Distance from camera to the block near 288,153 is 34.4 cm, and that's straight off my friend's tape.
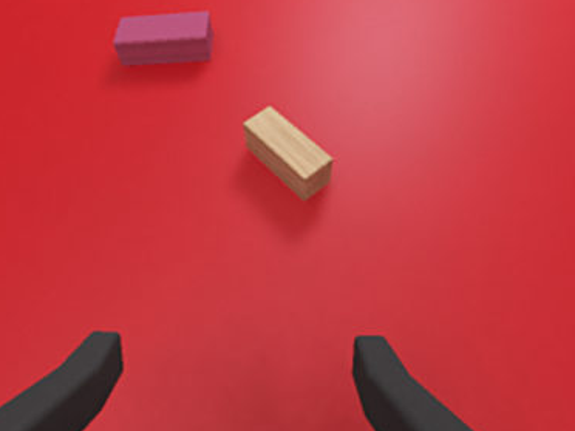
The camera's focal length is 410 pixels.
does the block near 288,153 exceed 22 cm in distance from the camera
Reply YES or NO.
YES
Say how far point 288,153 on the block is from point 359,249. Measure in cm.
Straight line: 9.7 cm.
